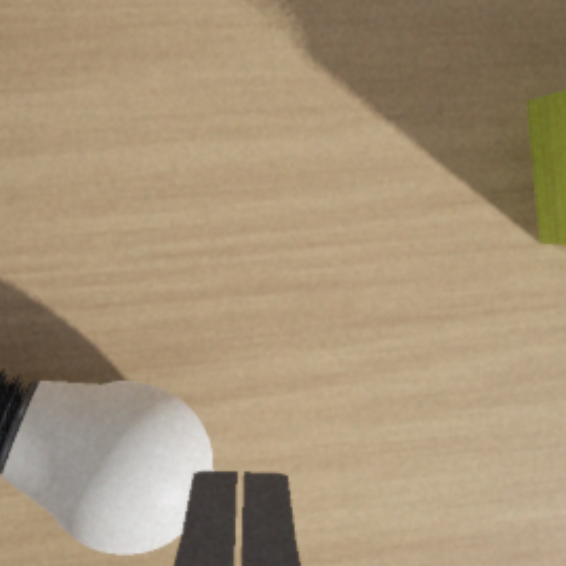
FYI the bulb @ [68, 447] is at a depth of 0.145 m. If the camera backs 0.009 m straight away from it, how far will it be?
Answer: 0.154 m.
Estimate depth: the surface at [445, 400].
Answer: ~0.186 m.
